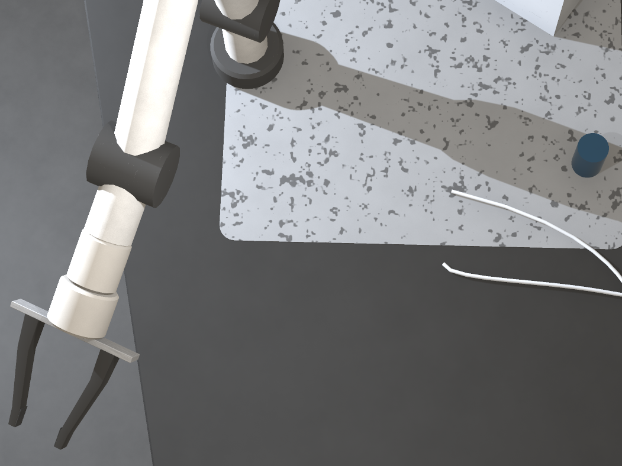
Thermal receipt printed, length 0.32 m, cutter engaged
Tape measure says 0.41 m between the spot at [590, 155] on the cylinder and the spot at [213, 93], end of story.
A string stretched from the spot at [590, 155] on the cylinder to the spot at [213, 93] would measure 0.41 m.
